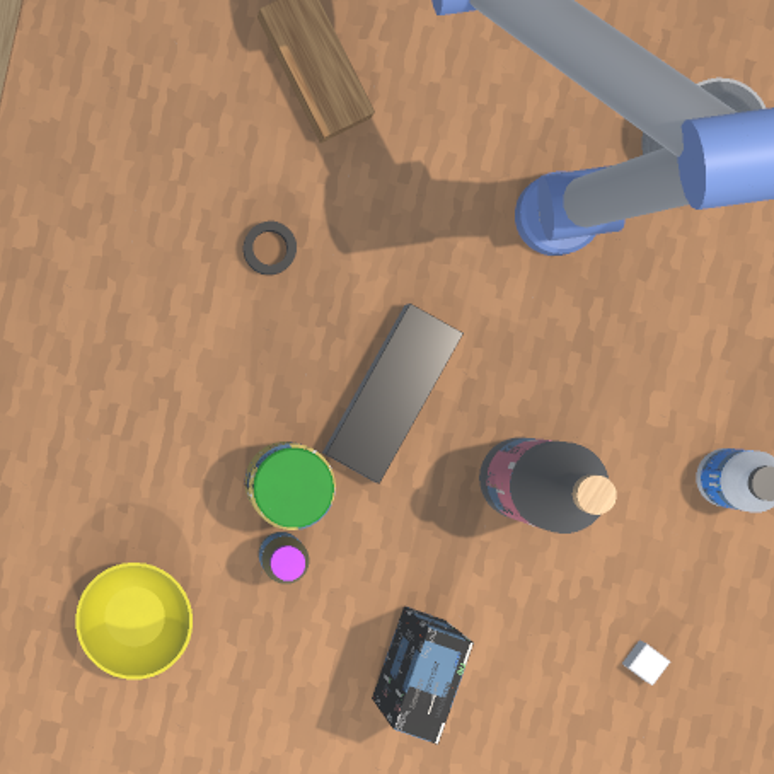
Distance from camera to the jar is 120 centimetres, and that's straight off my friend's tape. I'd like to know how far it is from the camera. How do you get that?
Depth = 120.0 cm (given)
So the depth is 120.0 cm.
